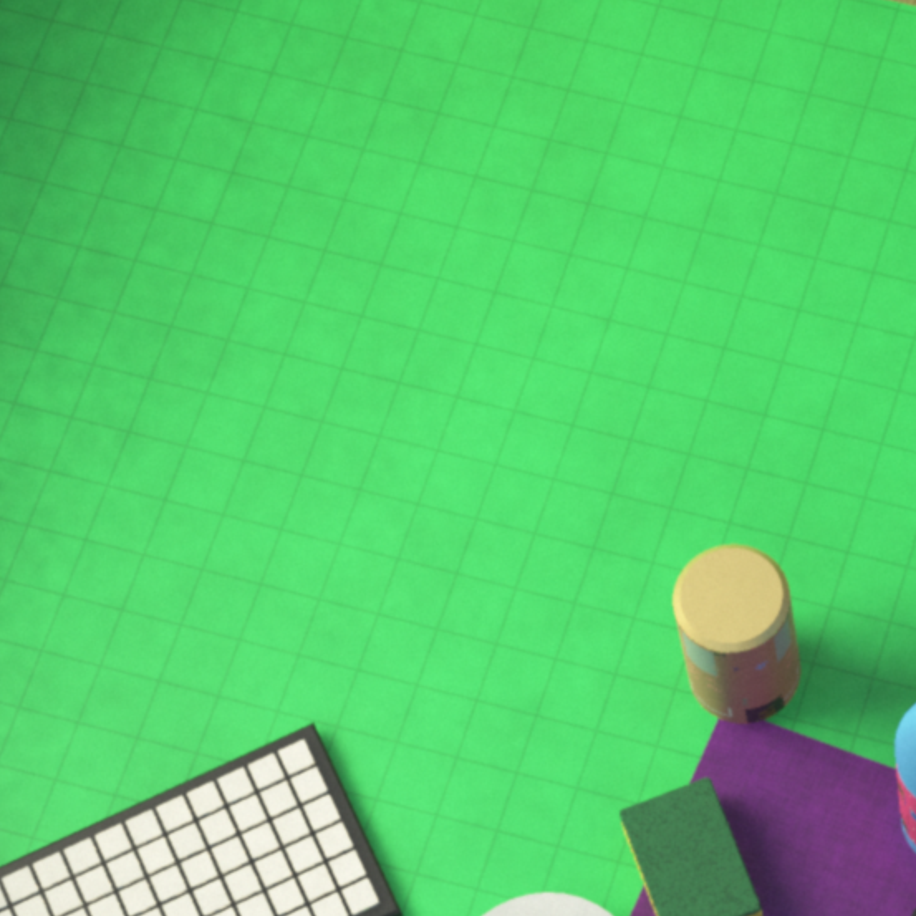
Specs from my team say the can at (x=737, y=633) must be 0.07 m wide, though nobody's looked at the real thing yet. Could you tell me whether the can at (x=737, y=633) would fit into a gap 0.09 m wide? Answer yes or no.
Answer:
Yes
